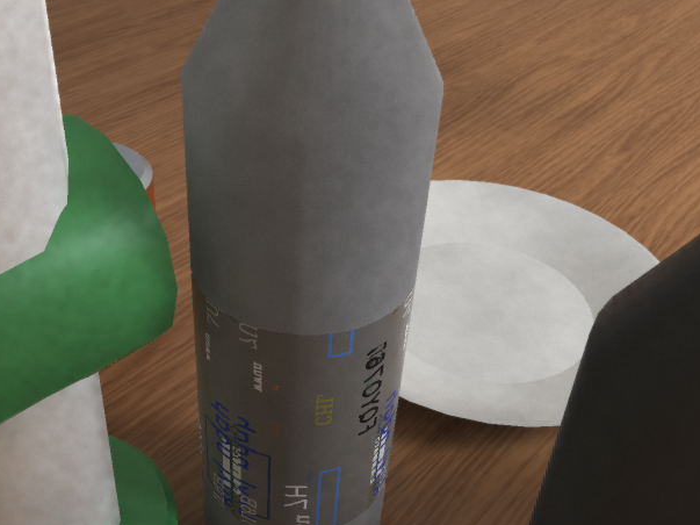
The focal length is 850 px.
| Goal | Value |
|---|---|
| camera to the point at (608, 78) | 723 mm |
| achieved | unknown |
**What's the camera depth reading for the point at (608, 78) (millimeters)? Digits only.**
870

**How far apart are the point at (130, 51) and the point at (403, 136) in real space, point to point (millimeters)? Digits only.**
658

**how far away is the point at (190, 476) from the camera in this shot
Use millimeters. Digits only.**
434

